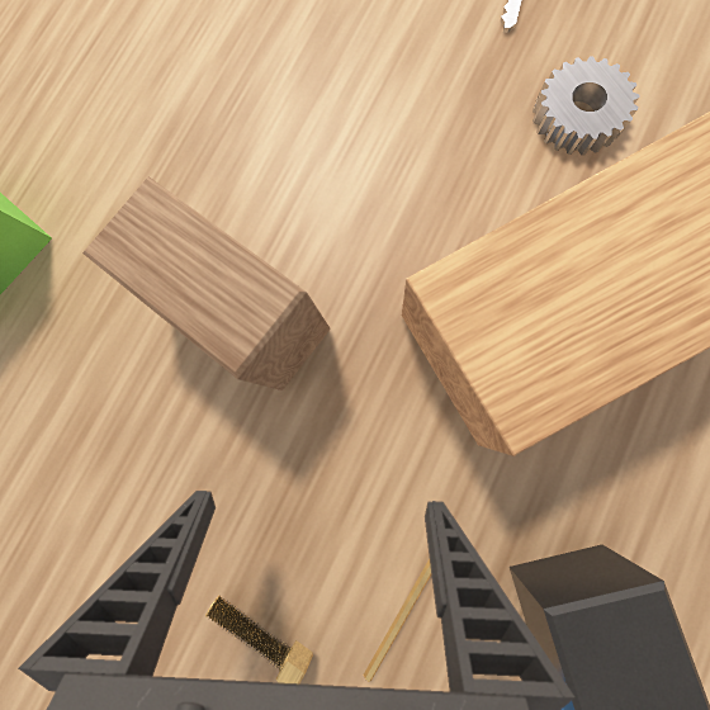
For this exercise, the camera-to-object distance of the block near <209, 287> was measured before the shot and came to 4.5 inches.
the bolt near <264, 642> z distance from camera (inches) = 5.4
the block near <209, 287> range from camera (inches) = 4.5
